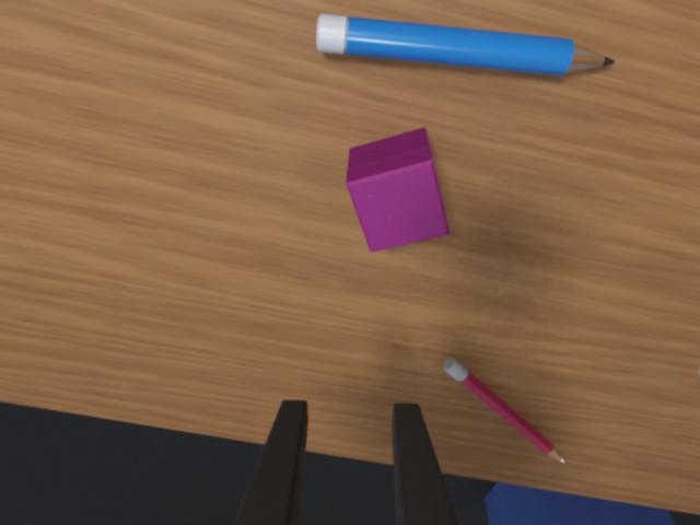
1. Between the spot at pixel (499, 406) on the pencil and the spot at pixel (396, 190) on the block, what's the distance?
I'd say 17.3 cm.
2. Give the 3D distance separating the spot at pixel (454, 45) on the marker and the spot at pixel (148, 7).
Just about 11 cm.
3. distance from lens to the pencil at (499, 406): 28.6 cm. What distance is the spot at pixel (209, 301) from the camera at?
Depth: 25.7 cm.
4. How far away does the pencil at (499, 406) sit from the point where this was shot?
28.6 cm, as you mentioned.
